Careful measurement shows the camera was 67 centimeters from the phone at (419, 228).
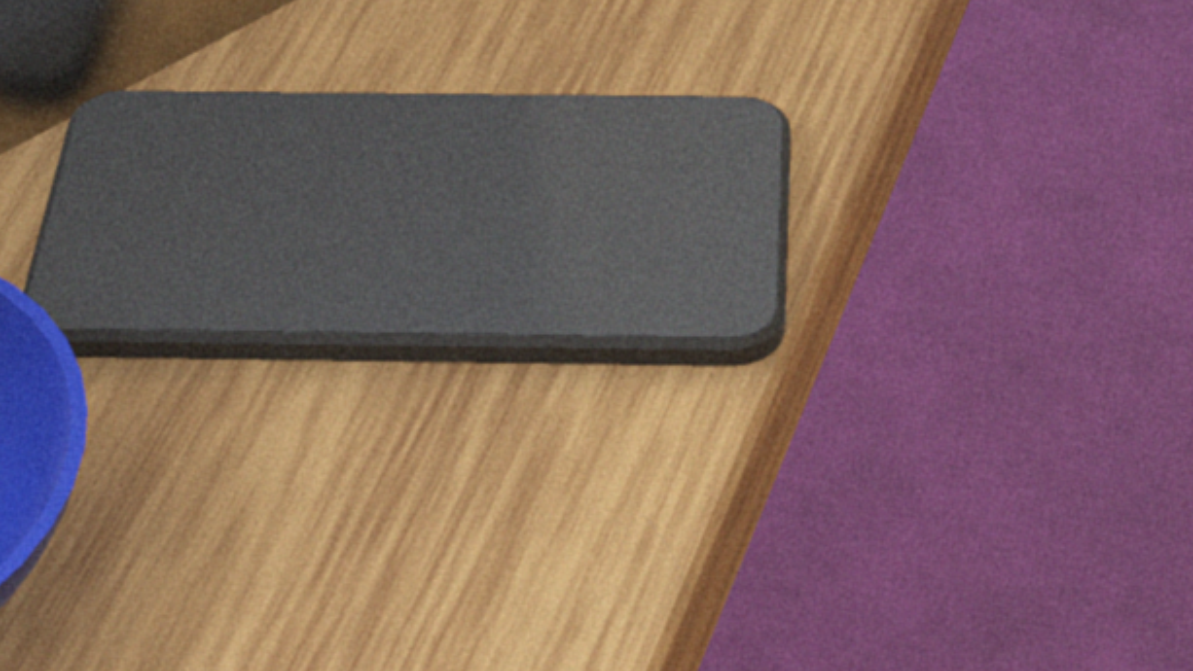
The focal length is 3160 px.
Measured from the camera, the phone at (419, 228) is 67 centimeters away.
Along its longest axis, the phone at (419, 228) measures 15.9 centimeters.
